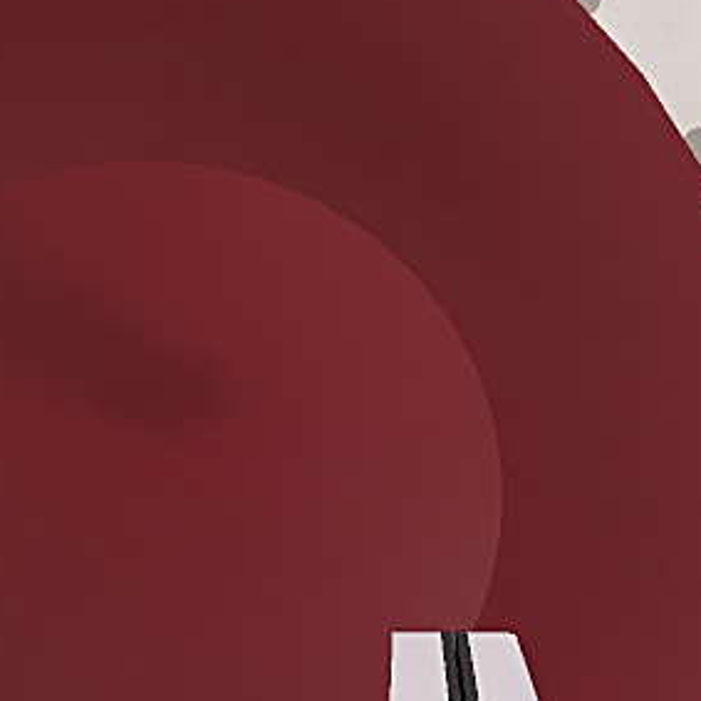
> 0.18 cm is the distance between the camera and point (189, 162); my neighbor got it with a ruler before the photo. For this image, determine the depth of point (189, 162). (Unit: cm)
Roughly 14.6 cm. The 0.18 cm figure must have the wrong number or unit.
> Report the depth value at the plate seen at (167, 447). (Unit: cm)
14.7 cm
